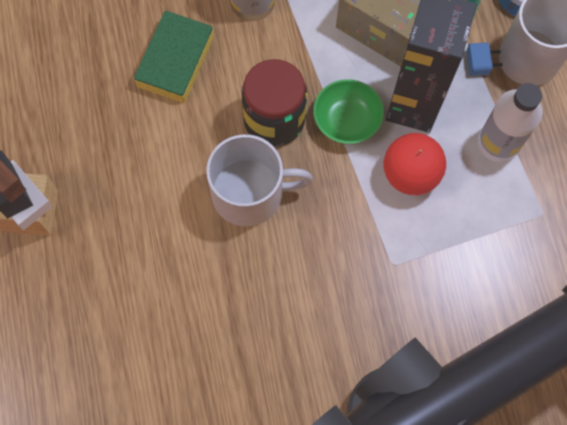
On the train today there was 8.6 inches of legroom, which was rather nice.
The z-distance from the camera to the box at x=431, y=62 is 39 inches.
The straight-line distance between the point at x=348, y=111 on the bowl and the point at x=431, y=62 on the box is 7.7 inches.
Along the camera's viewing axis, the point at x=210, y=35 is 46.5 inches out.
